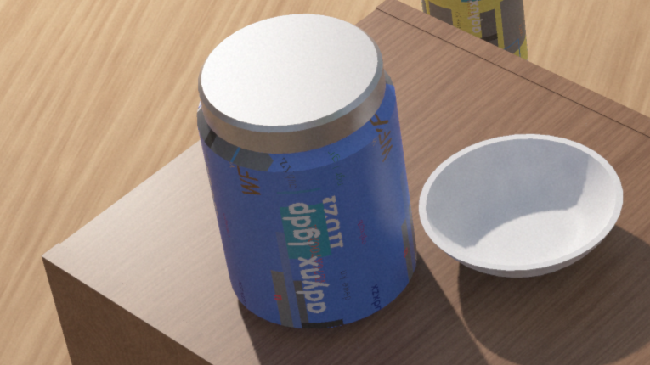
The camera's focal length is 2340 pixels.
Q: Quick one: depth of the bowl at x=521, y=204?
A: The depth is 104.1 cm.
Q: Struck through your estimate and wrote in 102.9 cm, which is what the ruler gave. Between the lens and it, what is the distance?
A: 102.9 cm from the camera.
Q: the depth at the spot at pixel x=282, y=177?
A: Depth: 92.9 cm.
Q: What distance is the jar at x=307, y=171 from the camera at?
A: Depth: 92.7 cm.
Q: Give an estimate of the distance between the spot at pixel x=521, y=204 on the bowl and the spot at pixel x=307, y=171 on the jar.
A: It comes to 13.9 cm.
